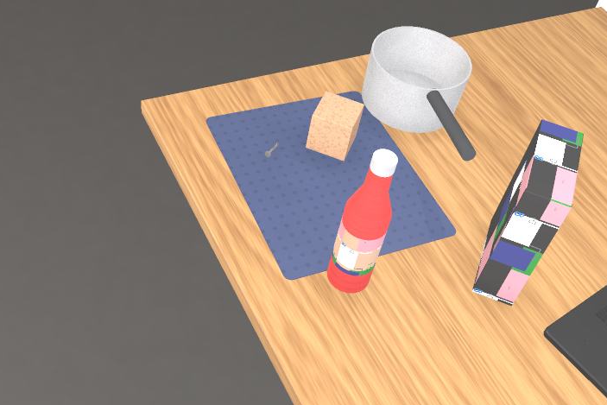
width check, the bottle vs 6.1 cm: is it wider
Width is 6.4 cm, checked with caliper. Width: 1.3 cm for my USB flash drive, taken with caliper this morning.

yes

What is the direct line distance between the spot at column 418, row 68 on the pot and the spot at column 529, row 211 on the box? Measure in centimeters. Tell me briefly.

58 cm

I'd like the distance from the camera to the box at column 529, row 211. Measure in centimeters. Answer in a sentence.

The depth is 106.1 cm.

